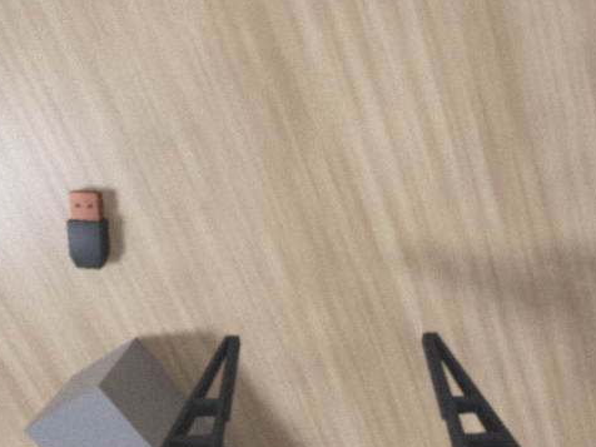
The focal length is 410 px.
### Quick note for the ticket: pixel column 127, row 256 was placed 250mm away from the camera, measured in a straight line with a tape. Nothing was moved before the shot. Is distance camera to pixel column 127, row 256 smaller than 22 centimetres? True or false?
False

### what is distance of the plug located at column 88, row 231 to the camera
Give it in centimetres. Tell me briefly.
Depth: 23.6 centimetres.

